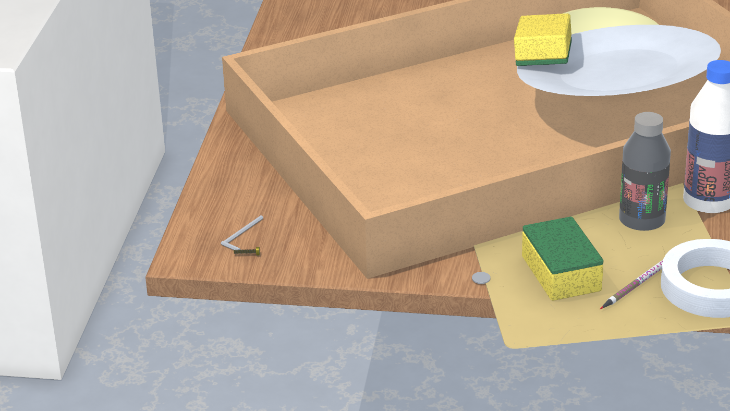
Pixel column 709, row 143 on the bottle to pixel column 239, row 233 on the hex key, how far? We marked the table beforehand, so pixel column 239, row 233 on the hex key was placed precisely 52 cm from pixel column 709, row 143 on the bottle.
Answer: 52 cm.
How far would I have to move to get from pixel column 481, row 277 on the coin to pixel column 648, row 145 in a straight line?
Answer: 23 cm.
